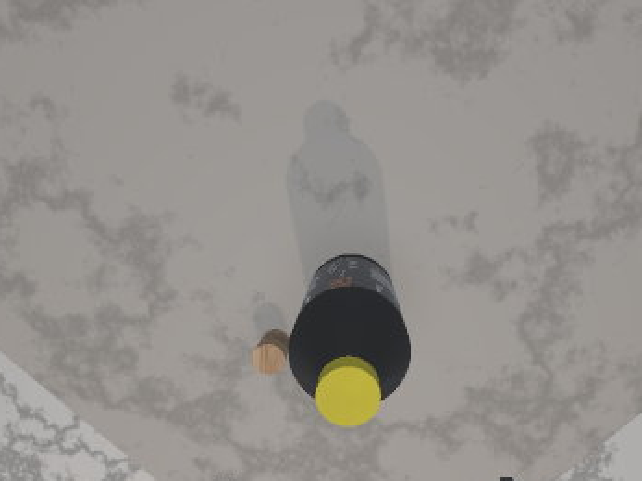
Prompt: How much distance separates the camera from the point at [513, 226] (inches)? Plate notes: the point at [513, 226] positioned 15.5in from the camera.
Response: 15.5in.

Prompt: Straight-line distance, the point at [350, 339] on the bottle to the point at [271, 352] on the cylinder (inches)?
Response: 5.8in.

